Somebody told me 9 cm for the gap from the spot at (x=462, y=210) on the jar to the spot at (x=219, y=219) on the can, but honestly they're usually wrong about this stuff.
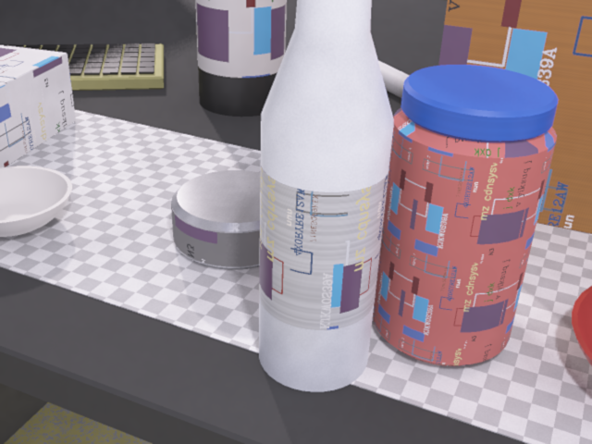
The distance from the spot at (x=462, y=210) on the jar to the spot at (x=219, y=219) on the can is 17 cm.
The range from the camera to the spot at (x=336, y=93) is 29 cm.
